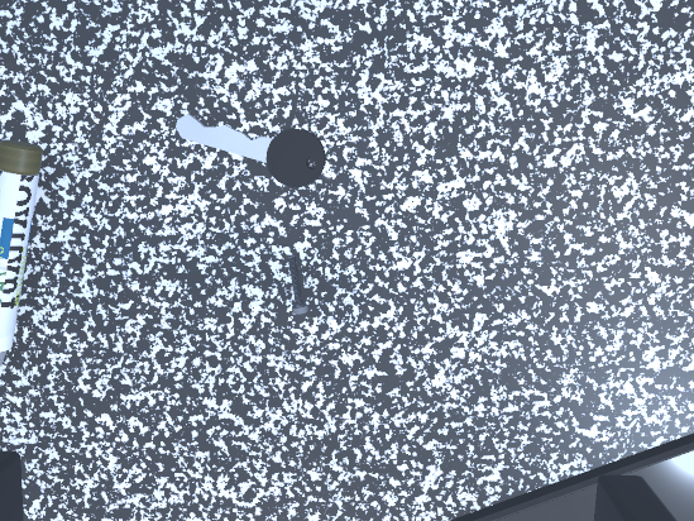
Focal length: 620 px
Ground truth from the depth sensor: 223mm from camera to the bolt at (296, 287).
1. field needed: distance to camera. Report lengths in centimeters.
22.3 cm
